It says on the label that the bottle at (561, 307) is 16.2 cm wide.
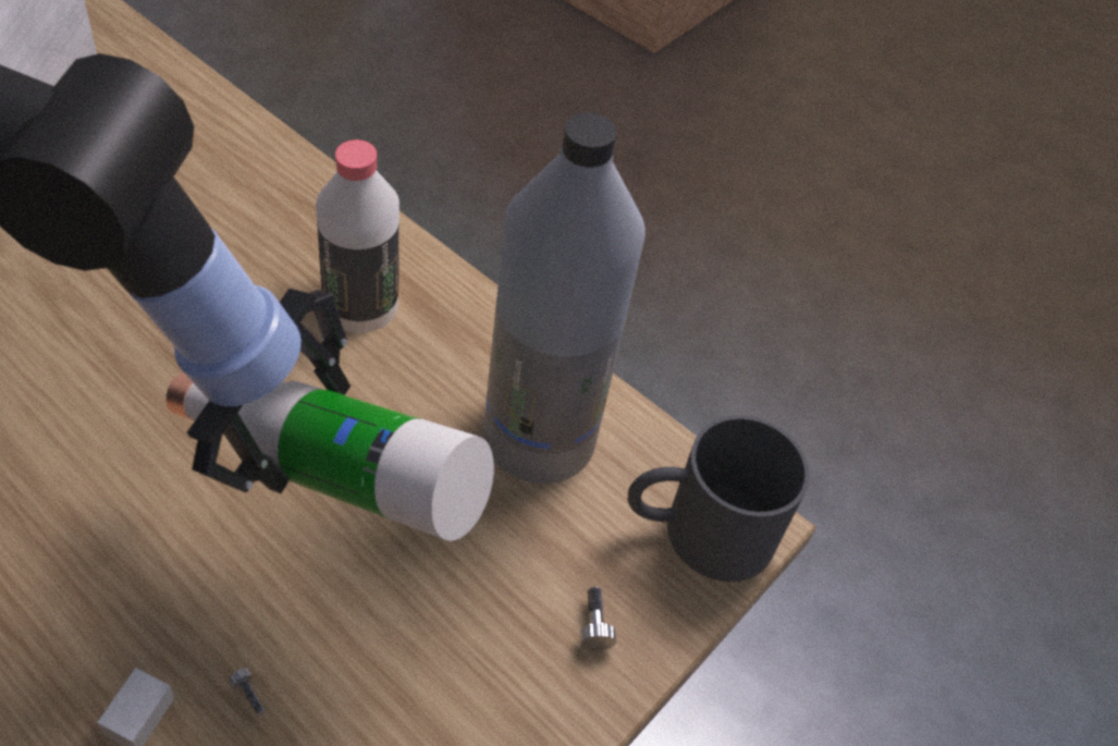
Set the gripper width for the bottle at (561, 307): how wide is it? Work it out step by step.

True span = 16.2 cm (from the question)
There's nothing to calculate: the width is 16.2 cm.
